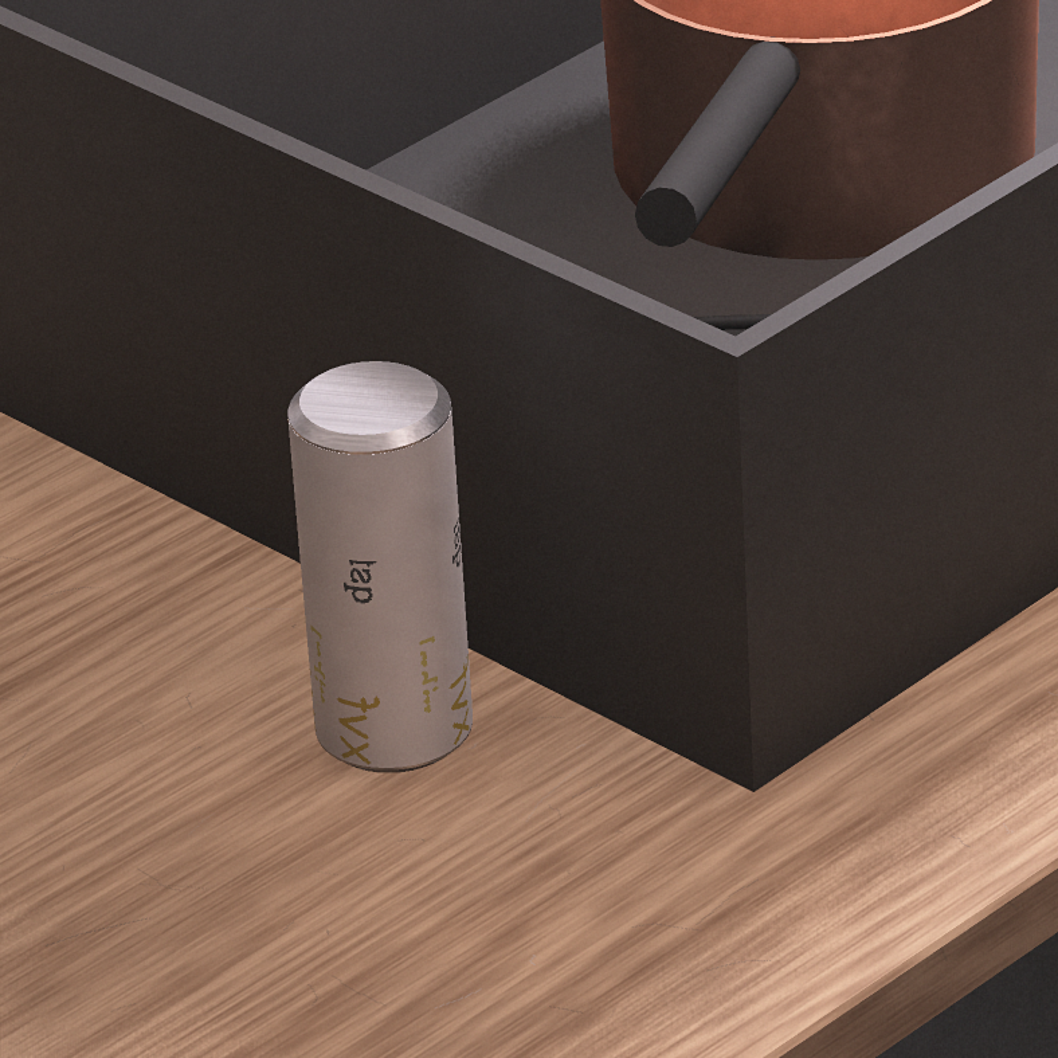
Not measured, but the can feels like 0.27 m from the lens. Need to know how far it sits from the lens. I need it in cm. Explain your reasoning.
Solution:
Actual size ≈ 5.2 cm
Edges: (302, 572), (461, 561)
Size in the image = √((461 - 302)² + (572 - 561)²) = 159 px
Focal length ≈ 5990 px
Distance = focal length × actual size / size in the image = 5990 × 5.2 / 159 = 195.9 cm
